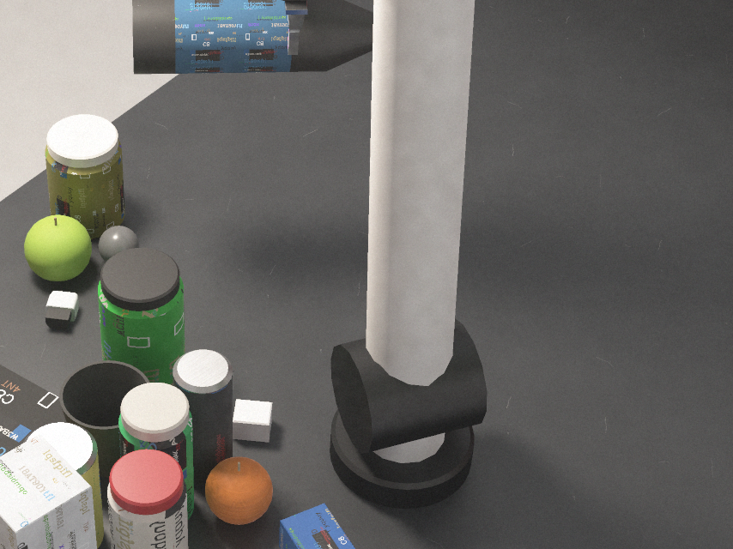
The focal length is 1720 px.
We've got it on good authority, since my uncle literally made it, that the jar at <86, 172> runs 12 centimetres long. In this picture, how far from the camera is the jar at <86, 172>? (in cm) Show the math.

Physical size = 12.0 cm (your figure)
Edge pixels: (81, 114), (87, 231)
Size in pixels = √((87 - 81)² + (231 - 114)²) = 117 px
Distance from the camera = focal length × physical size / size in pixels = 1720 × 12.0 / 117 = 176.4 cm
